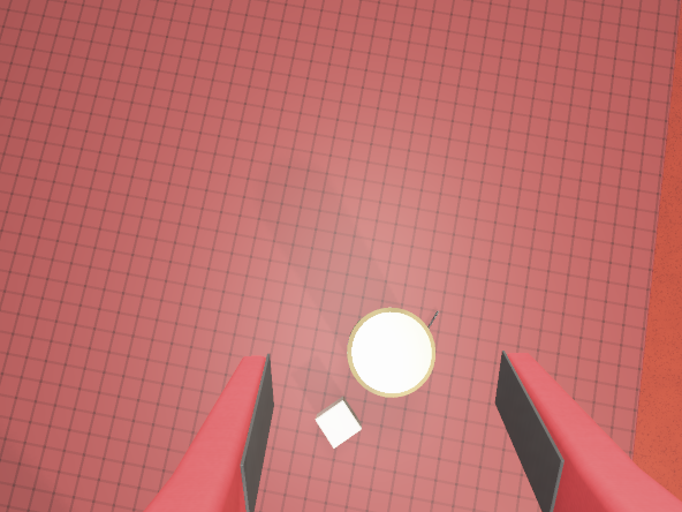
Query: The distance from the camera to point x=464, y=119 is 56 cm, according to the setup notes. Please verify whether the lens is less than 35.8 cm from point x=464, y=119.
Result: no
